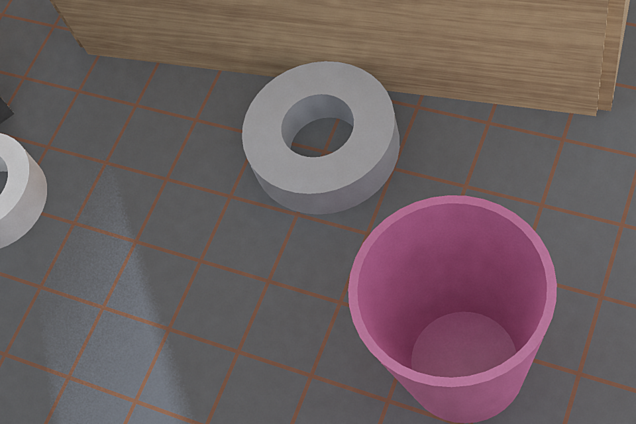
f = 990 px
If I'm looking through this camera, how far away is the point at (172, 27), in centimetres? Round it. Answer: 45
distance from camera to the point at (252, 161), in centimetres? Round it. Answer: 43
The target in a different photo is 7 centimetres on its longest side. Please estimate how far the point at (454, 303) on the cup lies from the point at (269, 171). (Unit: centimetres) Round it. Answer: 10
